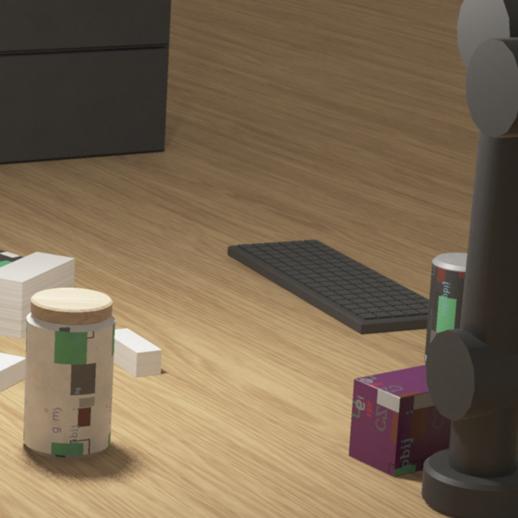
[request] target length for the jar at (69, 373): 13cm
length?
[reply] 16cm
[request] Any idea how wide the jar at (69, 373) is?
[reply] 8cm
